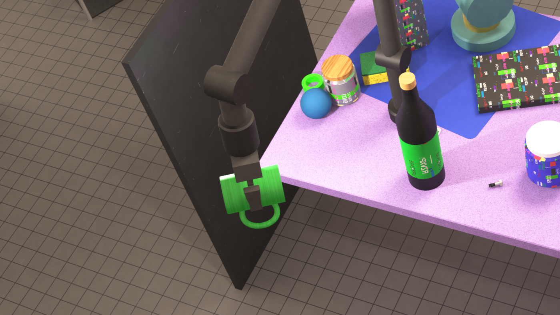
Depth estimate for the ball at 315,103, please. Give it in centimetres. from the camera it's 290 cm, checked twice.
290 cm.
